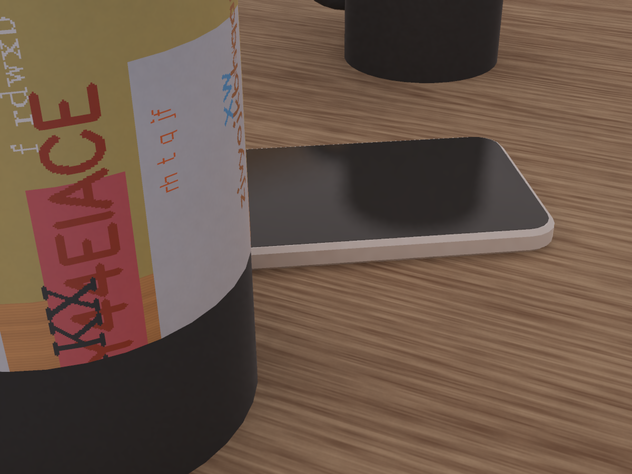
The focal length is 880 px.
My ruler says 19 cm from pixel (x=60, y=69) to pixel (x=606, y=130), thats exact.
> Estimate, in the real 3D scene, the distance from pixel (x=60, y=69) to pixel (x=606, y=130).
19 cm
